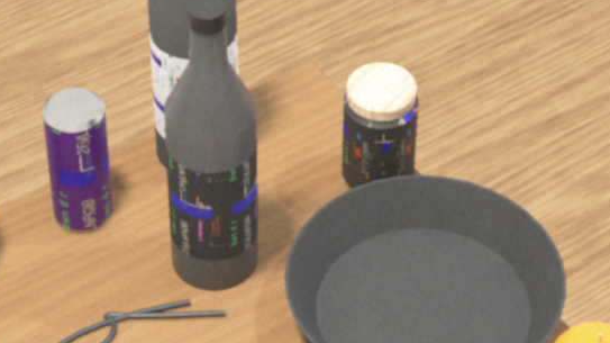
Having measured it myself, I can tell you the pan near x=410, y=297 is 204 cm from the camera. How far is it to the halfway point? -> 102 cm
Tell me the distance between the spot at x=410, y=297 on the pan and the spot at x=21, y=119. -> 154 cm
